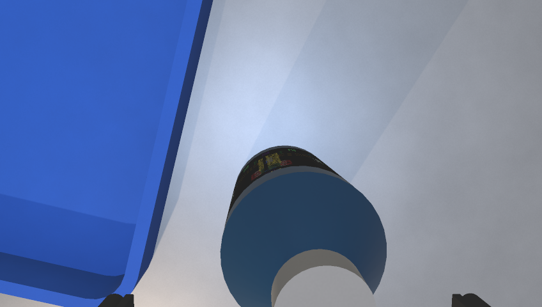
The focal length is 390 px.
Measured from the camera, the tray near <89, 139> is 25.5 cm away.
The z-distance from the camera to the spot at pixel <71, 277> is 25.2 cm.
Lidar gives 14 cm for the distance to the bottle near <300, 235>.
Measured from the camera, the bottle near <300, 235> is 14 cm away.
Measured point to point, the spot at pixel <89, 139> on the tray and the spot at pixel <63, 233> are 7 cm apart.
